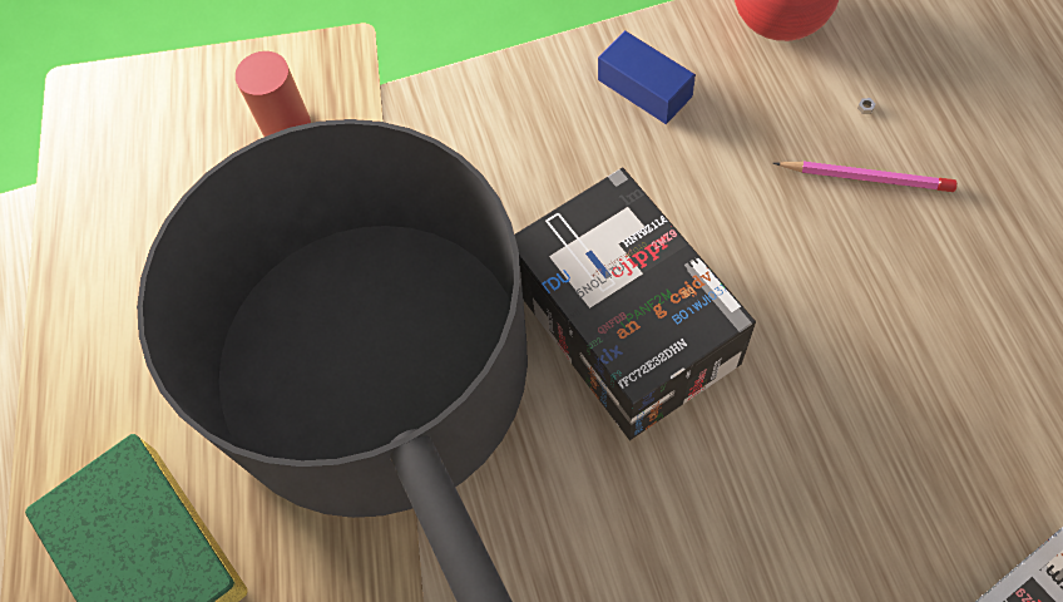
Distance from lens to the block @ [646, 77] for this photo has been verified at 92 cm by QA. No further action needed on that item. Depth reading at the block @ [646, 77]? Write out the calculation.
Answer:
Depth ≈ 92.0 cm (from the question)
No estimate is needed, so the answer is 92.0 cm.
